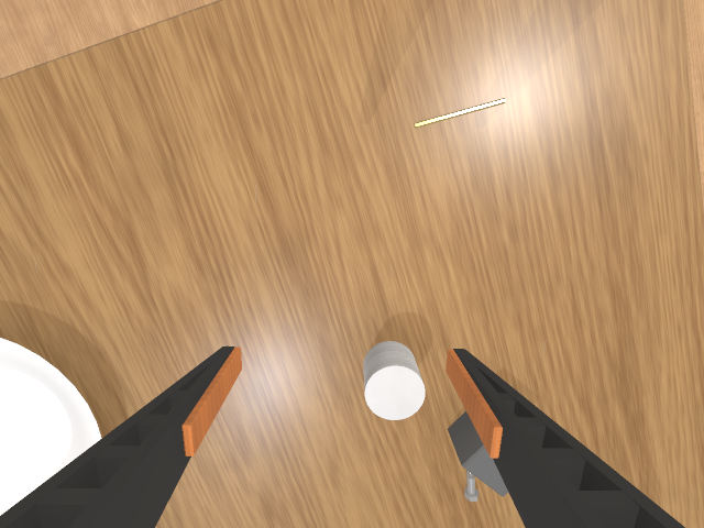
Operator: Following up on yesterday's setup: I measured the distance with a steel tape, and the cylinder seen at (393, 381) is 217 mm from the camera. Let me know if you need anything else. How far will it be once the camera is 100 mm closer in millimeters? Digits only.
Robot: 117
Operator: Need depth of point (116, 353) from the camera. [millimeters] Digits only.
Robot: 254
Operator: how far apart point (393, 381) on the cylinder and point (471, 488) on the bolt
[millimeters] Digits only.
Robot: 130
